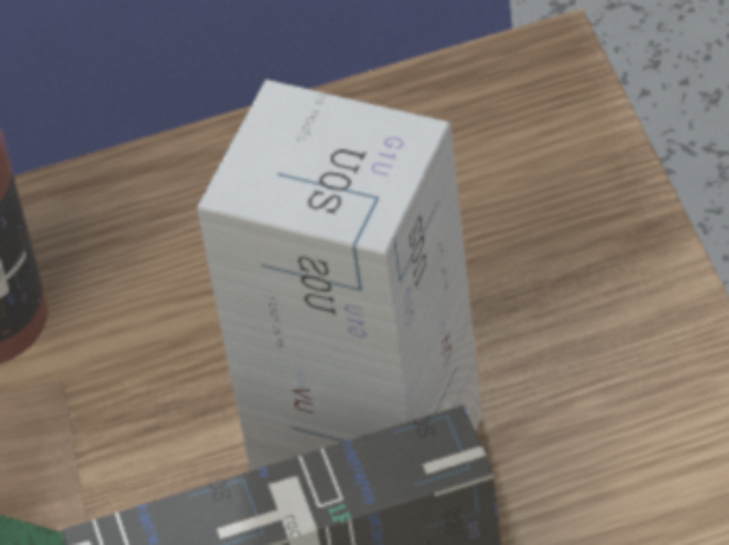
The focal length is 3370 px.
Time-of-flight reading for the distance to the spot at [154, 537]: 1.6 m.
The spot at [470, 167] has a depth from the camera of 1.88 m.
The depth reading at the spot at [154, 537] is 1.6 m.
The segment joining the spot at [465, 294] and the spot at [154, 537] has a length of 0.21 m.
